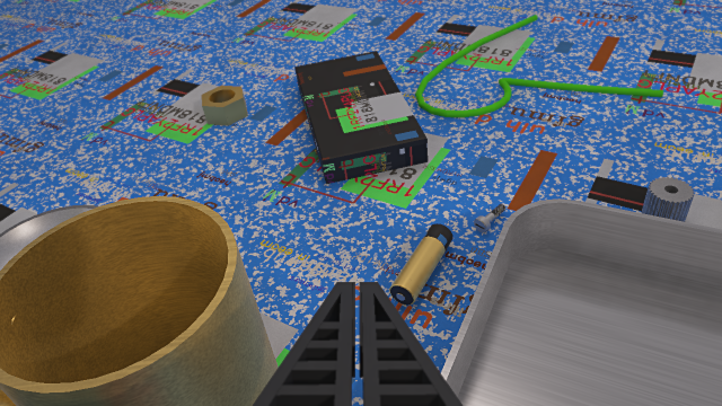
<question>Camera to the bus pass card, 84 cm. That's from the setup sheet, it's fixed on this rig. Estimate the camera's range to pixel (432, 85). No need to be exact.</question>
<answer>46 cm.</answer>
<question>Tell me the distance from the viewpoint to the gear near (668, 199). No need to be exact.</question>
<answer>30 cm.</answer>
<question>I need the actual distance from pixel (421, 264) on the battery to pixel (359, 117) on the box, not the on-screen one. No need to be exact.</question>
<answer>14 cm.</answer>
